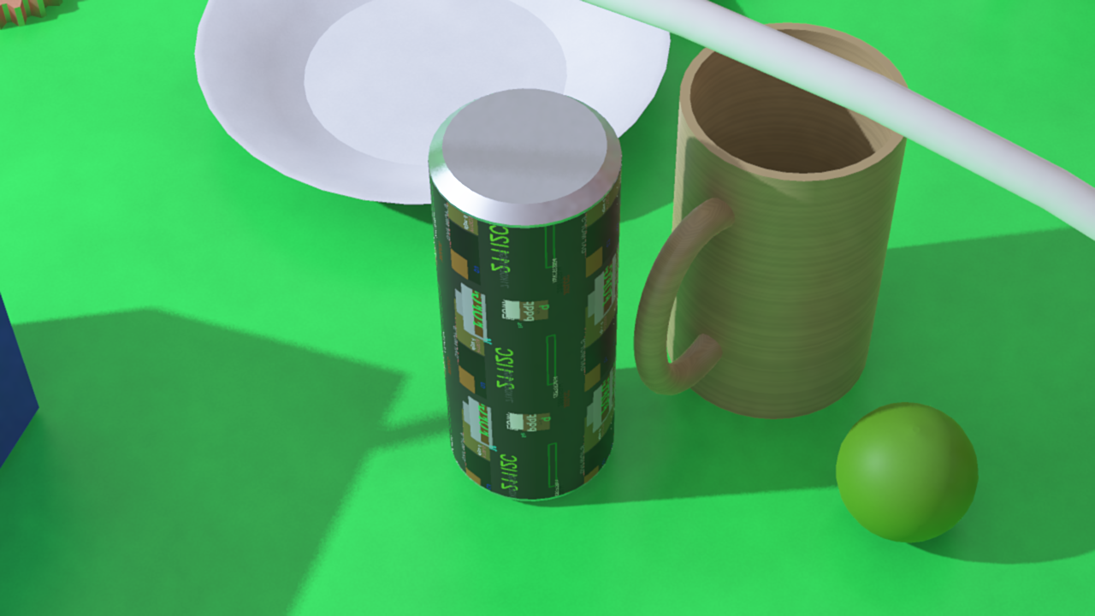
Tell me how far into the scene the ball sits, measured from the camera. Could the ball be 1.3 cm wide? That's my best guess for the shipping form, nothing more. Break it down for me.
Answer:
Physical size ~ 4.2 cm
Endpoints: (837, 472), (978, 472)
Size in the image = 978 - 837 = 141 px
Focal length ~ 1930 px
Distance from the camera = focal length * physical size / size in the image = 1930 * 4.2 / 141 = 57.5 cm
